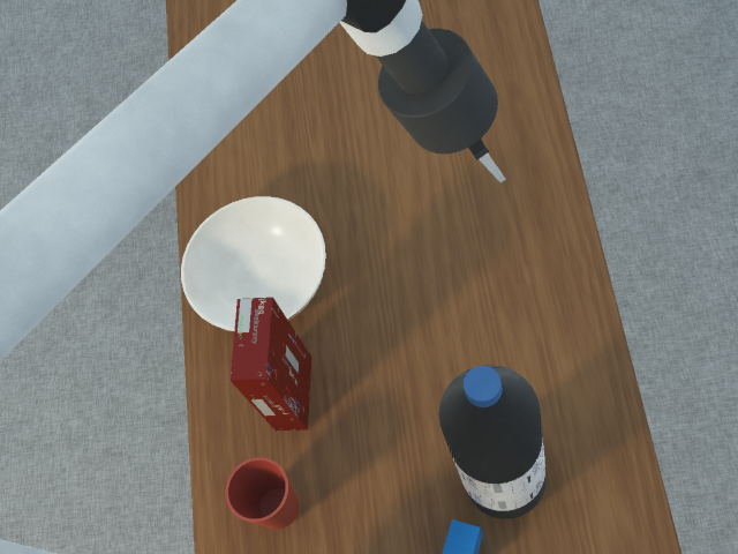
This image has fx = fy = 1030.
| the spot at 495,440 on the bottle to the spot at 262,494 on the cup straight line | 37 centimetres |
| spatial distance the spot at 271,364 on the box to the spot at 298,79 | 49 centimetres |
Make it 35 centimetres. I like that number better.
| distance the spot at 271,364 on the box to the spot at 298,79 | 49 centimetres |
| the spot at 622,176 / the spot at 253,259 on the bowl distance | 121 centimetres |
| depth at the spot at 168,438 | 217 centimetres |
